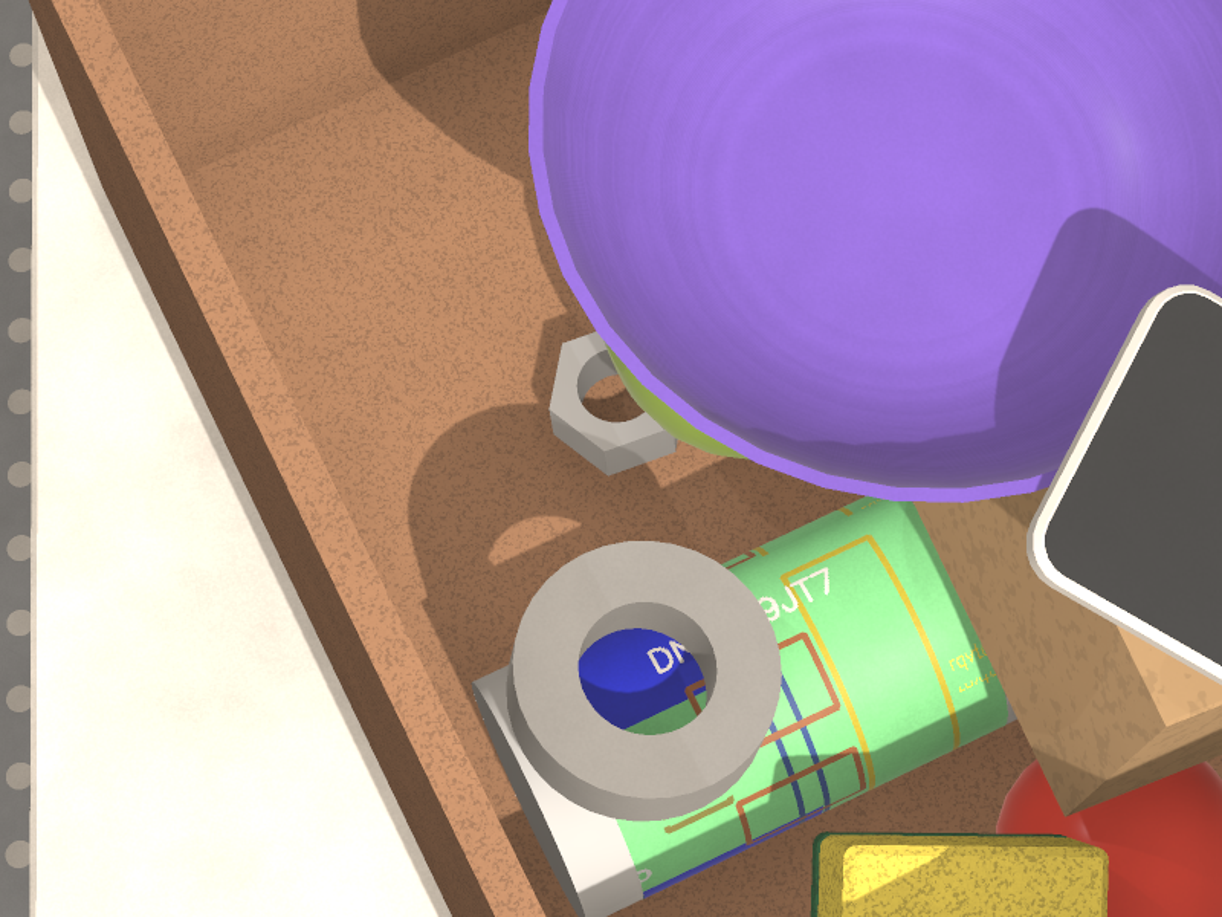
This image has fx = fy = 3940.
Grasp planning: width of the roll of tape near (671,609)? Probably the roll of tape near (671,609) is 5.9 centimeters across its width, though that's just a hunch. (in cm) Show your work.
Depth ≈ 89.9 cm
Edges: (521, 620), (761, 740)
Span in pixels = √((761 - 521)² + (740 - 620)²) = 268 px
Physical span = depth · span in pixels / focal length = 89.9 · 268 / 3940 = 6.1 cm
